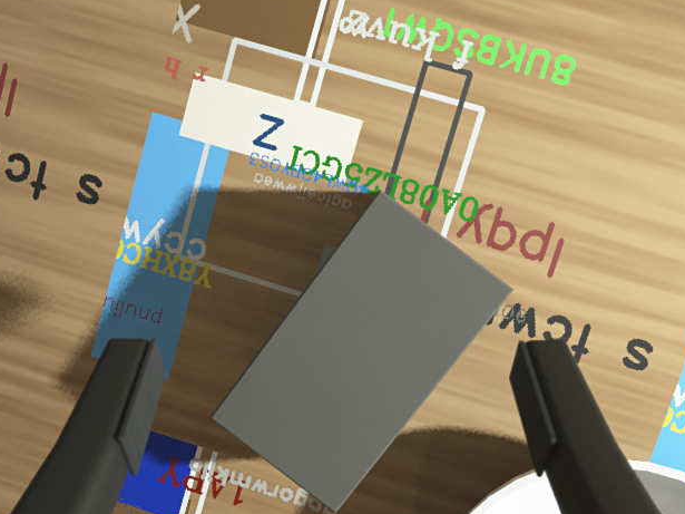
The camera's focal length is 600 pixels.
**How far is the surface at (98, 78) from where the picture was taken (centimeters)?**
~24.6 centimeters

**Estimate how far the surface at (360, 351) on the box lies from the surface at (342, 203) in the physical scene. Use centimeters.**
~7.1 centimeters

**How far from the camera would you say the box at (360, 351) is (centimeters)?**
~19.4 centimeters

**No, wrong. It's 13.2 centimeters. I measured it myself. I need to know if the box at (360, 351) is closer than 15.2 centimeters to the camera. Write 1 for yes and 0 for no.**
1

